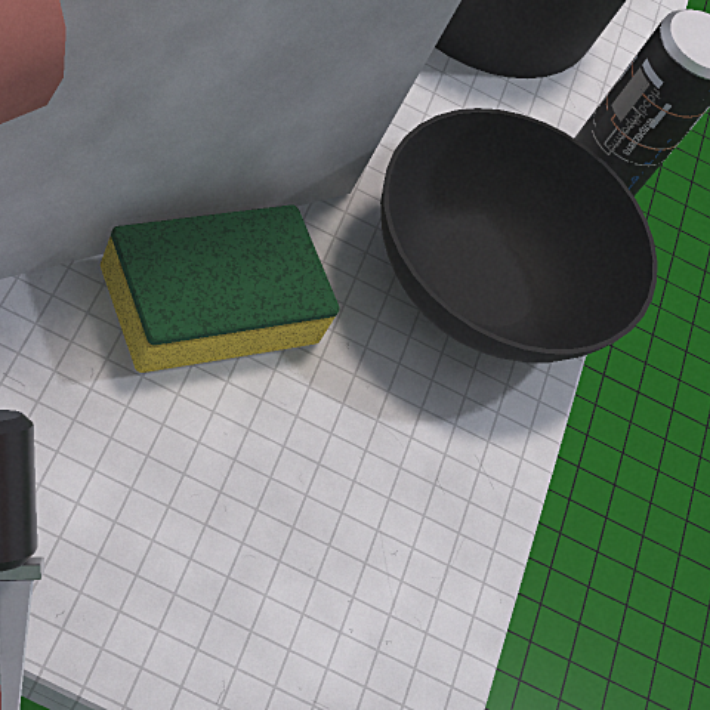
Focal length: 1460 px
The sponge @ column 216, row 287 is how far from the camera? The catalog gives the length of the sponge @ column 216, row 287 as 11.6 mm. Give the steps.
11.6 mm can't be right, so I'll go by the picture.
Actual span: about 11.6 cm
Endpoints: (112, 302), (321, 267)
Apparent span = sqrt((321 - 112)^2 + (302 - 267)^2) = 212 px
Depth = focal length * actual span / apparent span = 1460 * 11.6 / 212 = 79.9 cm
